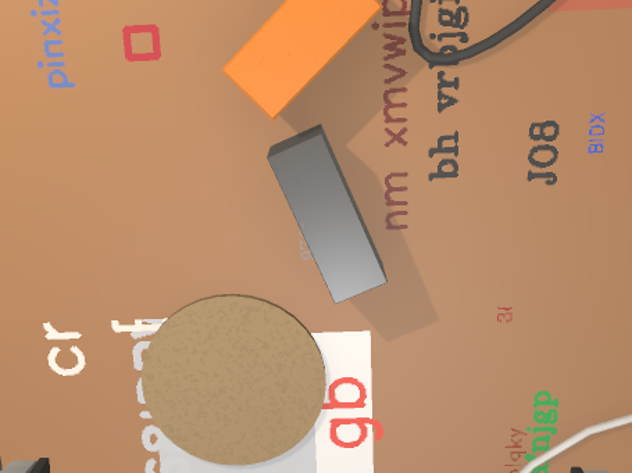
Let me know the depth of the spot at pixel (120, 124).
432 millimeters

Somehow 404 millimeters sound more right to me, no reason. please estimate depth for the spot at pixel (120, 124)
432 millimeters

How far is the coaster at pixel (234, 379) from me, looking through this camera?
464 millimeters

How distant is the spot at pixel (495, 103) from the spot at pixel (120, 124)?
192 millimeters

